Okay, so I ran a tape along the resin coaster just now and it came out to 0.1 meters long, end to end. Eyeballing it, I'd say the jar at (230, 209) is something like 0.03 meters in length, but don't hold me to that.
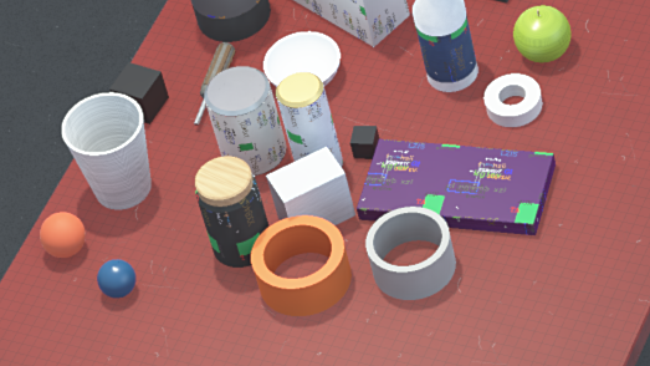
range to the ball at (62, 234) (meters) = 3.9
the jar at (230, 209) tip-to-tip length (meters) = 0.13
